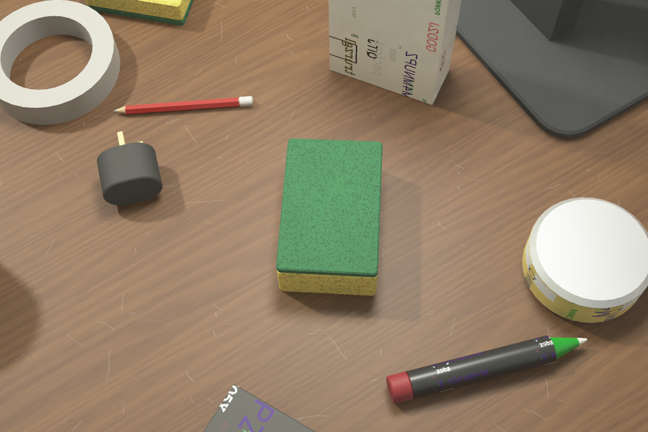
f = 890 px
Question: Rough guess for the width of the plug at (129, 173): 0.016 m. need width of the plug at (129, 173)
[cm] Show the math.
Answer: Distance from the camera ≈ 66.6 cm
Edges: (98, 173), (156, 161)
Size in the image = √((156 − 98)² + (173 − 161)²) = 59 px
True size = distance from the camera × size in the image ÷ focal length = 66.6 × 59 ÷ 890 = 4.4 cm
